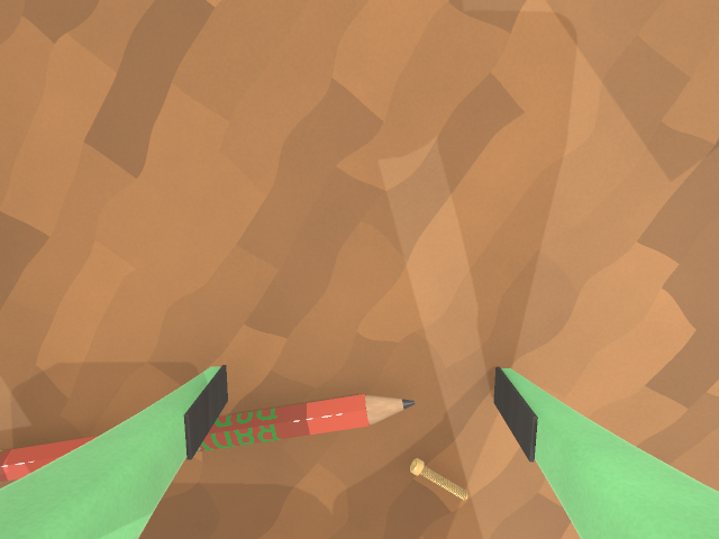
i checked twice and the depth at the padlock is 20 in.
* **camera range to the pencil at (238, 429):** 5 in.
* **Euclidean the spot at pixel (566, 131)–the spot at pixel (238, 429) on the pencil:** 5 in.
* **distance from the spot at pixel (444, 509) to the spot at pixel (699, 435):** 3 in.
